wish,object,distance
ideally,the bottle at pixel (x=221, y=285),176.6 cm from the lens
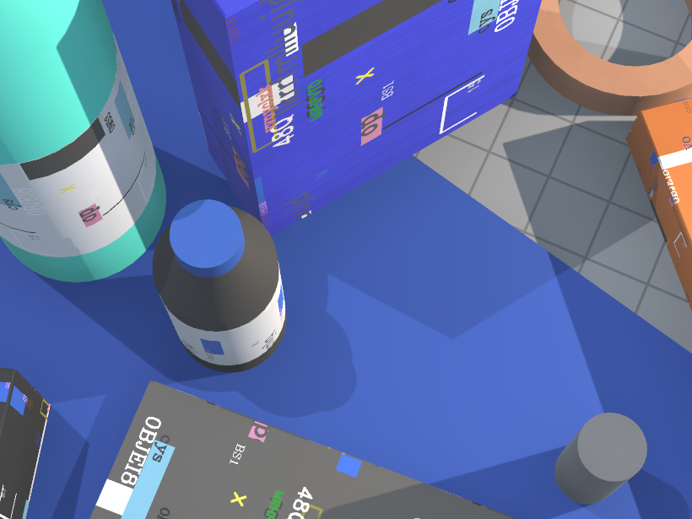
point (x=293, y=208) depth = 66.6 cm
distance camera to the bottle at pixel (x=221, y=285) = 56.4 cm
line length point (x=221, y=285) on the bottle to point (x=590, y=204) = 22.4 cm
